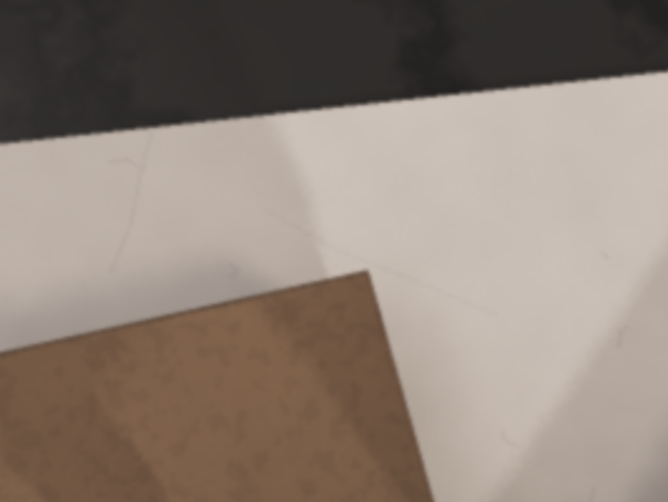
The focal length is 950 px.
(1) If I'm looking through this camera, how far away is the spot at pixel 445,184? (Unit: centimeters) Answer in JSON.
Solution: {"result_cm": 16}
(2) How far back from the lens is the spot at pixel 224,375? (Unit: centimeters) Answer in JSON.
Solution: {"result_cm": 11.6}
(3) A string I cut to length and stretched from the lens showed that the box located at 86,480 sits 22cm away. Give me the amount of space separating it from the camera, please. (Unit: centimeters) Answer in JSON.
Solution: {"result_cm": 22}
